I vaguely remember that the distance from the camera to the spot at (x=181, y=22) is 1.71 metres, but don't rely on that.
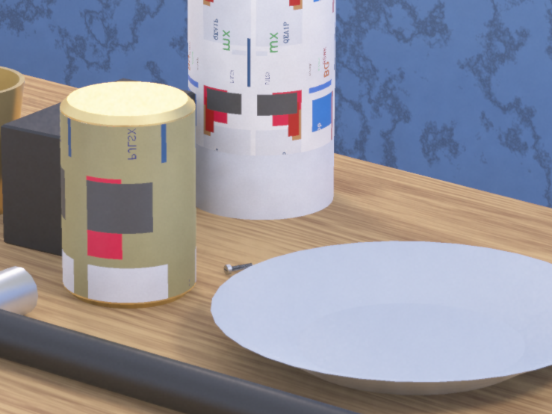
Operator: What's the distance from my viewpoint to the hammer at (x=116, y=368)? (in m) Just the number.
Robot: 1.52
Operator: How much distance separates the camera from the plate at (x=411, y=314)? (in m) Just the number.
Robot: 1.64
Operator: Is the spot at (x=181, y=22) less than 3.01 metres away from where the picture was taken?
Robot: yes
